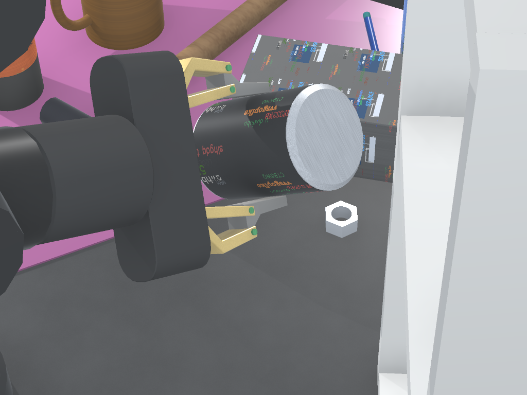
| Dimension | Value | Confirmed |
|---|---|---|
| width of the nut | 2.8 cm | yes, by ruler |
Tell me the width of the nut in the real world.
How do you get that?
True size = 2.8 cm (given)
Answer: 2.8 cm
